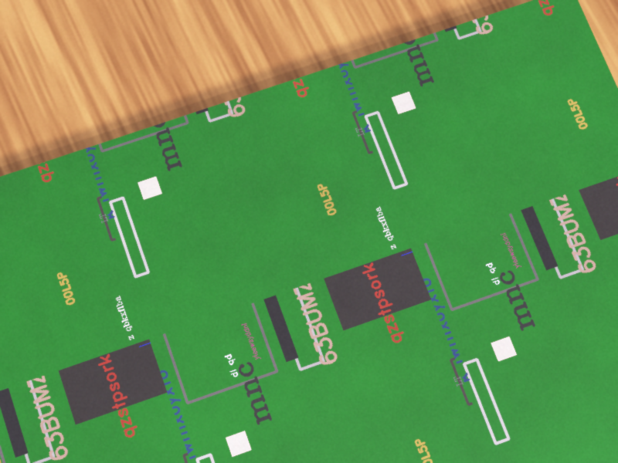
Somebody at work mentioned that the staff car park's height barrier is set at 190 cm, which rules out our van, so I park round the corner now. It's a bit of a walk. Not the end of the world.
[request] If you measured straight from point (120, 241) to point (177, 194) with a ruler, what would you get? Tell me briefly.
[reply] Just about 2.5 cm.
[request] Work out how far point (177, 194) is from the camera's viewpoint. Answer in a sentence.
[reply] The camera is 48.1 cm from point (177, 194).
